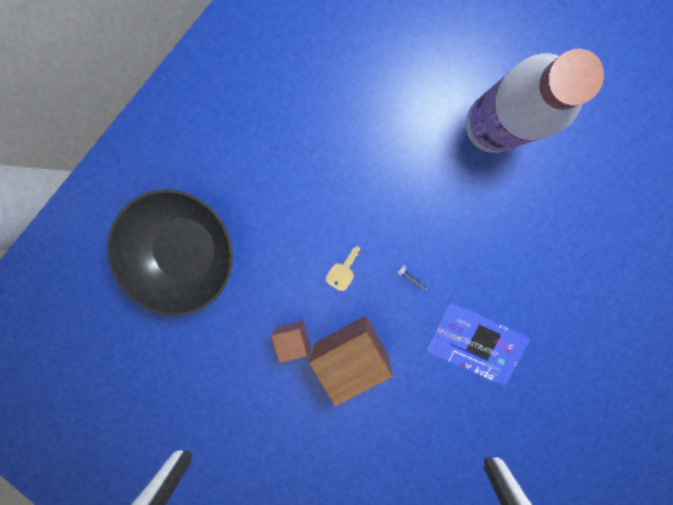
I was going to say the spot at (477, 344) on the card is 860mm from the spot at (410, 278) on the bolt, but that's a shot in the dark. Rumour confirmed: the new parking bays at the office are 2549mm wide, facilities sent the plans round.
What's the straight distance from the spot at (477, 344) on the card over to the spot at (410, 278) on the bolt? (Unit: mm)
The direct distance between the spot at (477, 344) on the card and the spot at (410, 278) on the bolt works out to 94mm.
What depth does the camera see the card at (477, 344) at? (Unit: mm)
The scene depth at the card at (477, 344) is 401mm.
